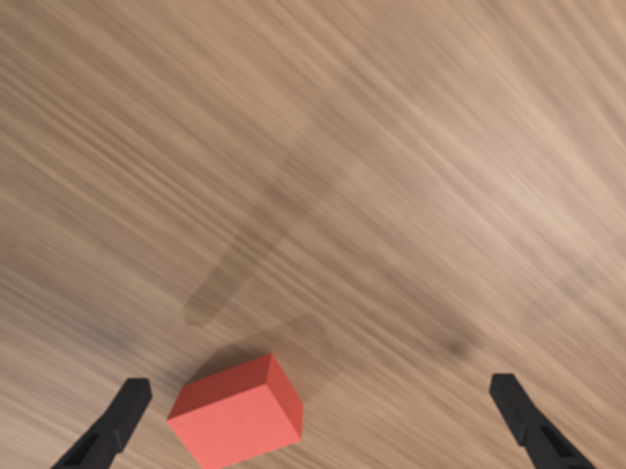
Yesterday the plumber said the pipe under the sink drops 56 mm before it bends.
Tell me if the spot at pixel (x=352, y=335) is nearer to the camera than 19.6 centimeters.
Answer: yes
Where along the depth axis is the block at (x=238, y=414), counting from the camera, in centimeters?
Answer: Somewhere near 12.1 centimeters.
